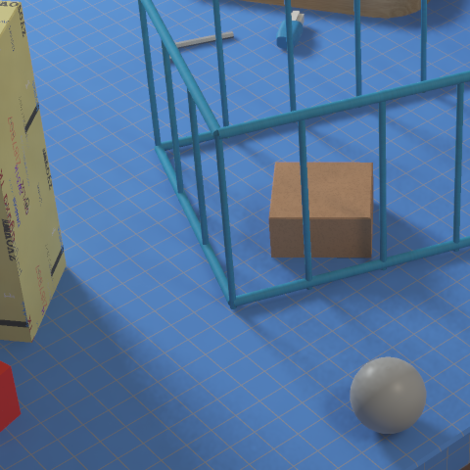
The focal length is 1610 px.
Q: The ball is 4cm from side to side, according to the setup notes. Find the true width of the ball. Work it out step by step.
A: Real size = 4.0 cm (your figure)
There's nothing to calculate: the width is 4.0 cm.
